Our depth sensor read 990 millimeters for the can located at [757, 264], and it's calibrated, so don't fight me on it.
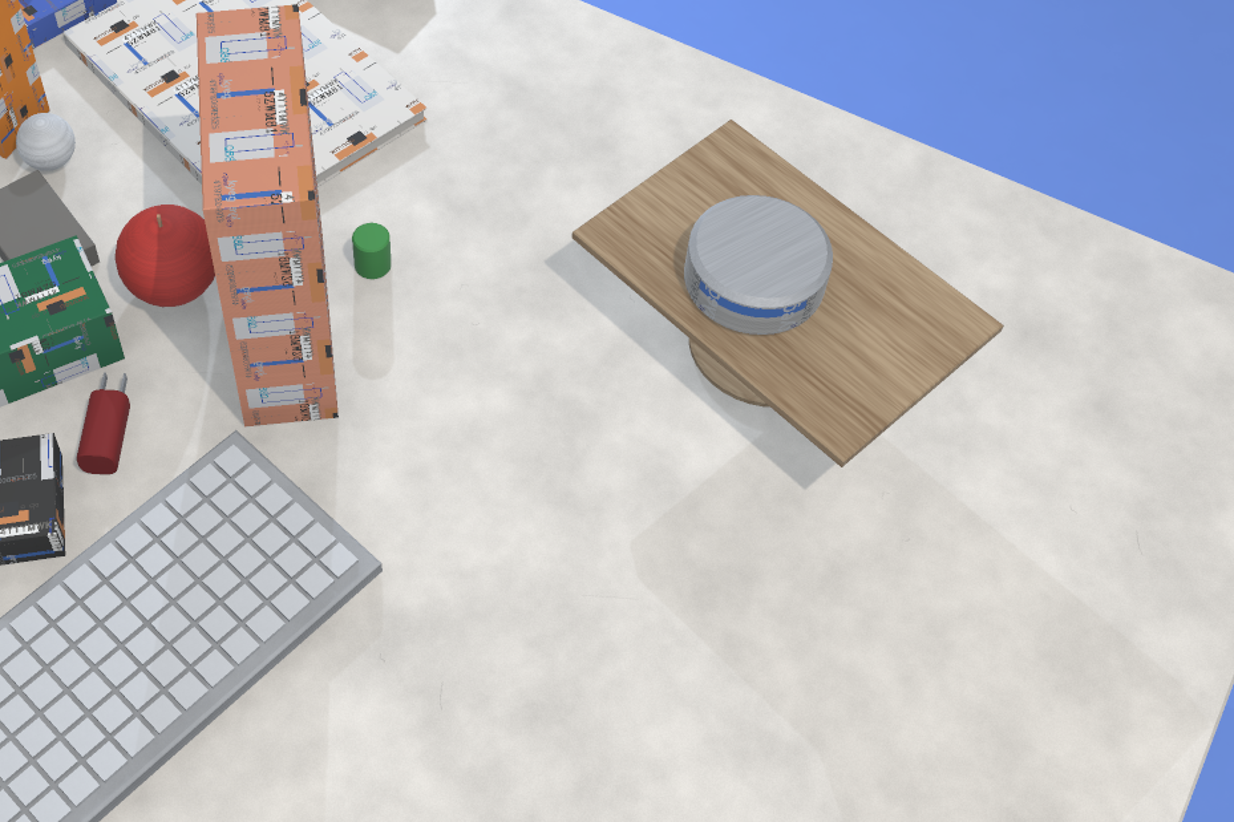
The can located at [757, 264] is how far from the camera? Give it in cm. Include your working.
Distance = 99.0 cm (your figure)
No estimate is needed, so the answer is 99.0 cm.
